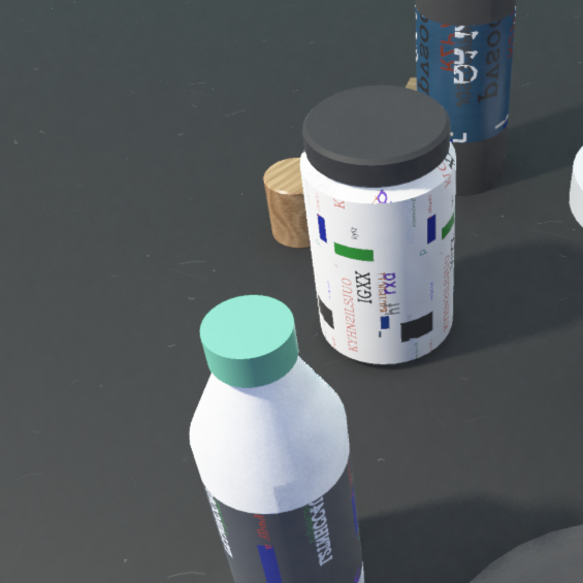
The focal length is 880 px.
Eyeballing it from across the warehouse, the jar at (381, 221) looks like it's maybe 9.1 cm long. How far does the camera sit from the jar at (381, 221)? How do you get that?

True span ≈ 14.1 cm
Opposite edges: (378, 86), (378, 363)
Span in pixels = 363 - 86 = 277 px
Depth = focal length × true span / span in pixels = 880 × 14.1 / 277 = 44.8 cm
